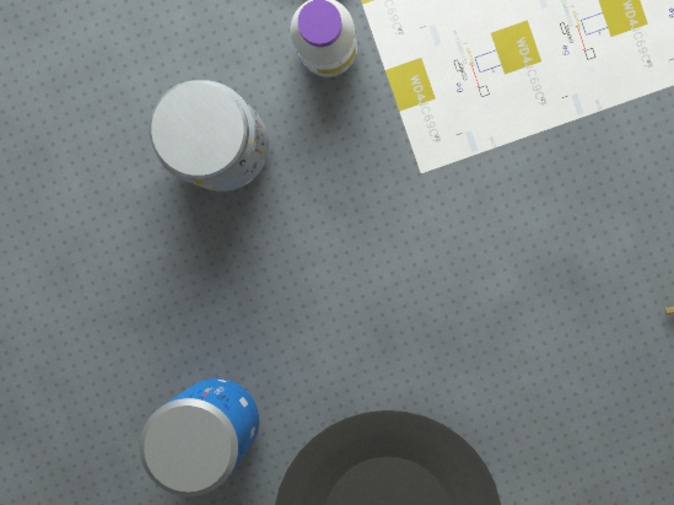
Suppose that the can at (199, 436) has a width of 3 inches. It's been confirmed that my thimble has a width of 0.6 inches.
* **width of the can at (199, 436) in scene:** 3 inches
